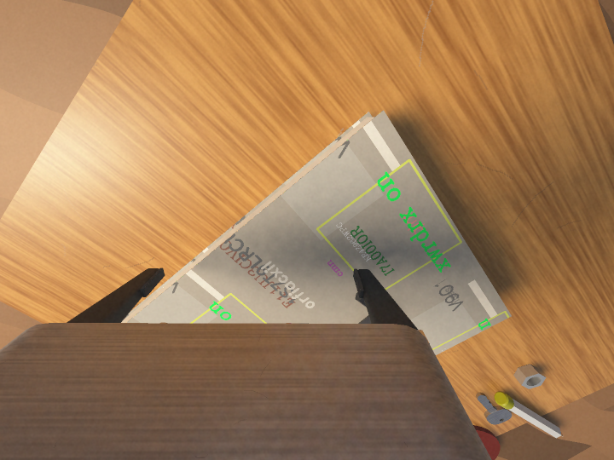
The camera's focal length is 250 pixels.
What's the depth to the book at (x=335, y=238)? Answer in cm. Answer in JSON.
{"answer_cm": 12.3}
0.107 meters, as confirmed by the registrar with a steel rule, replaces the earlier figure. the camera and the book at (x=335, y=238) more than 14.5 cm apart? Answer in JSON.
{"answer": false}
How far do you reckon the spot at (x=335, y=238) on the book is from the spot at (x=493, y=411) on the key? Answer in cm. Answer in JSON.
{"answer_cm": 20.6}
